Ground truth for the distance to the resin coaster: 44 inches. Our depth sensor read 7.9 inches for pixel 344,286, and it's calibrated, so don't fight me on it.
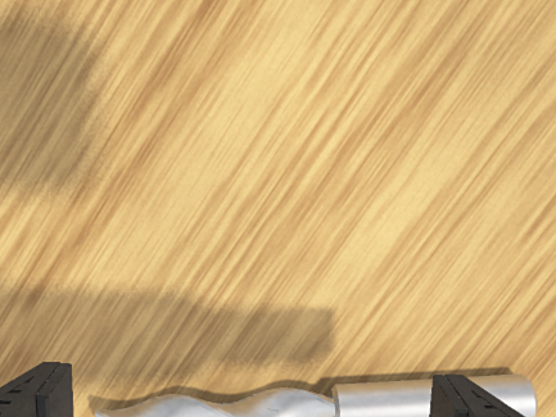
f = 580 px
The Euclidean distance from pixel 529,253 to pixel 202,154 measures 4.5 inches.
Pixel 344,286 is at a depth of 7.9 inches.
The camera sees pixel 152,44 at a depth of 7.3 inches.
